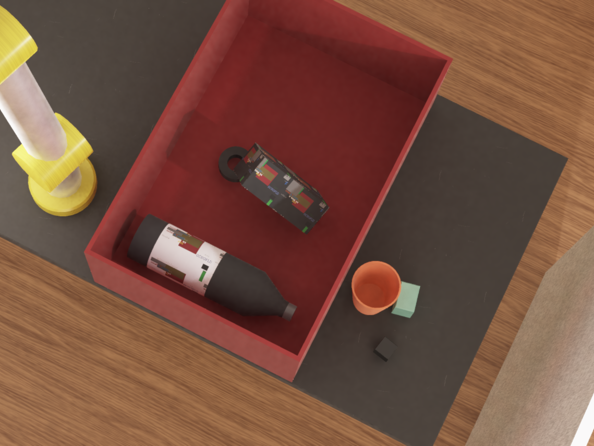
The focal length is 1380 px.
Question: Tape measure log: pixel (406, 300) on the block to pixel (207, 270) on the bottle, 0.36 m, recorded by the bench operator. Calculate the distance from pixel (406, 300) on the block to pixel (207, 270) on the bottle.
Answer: 0.36 m.

